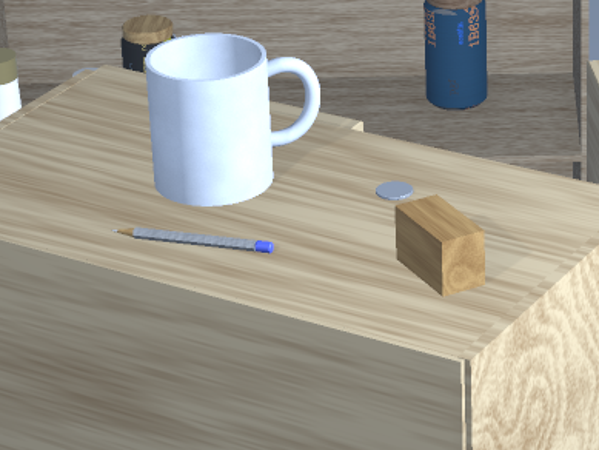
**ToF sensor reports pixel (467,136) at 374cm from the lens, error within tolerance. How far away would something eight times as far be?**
2992cm.

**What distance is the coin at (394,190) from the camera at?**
191cm.

